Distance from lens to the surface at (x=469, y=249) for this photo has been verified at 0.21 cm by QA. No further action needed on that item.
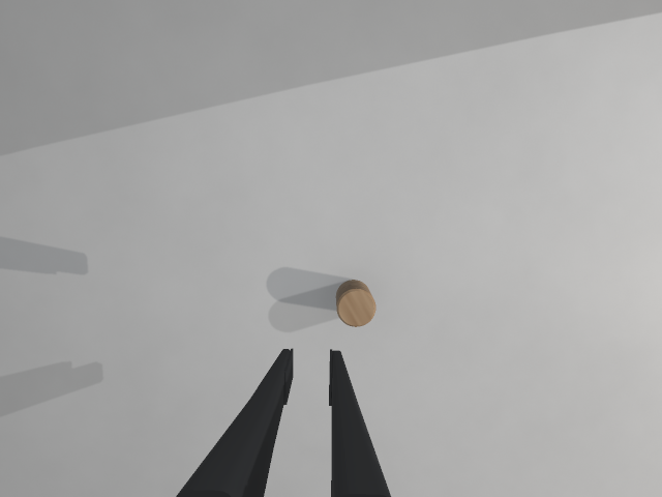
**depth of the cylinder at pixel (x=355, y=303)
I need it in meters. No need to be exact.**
0.19 metres

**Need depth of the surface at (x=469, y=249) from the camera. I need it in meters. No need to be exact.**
About 0.21 metres, going by the photo. Is 0.21 cm a typo?

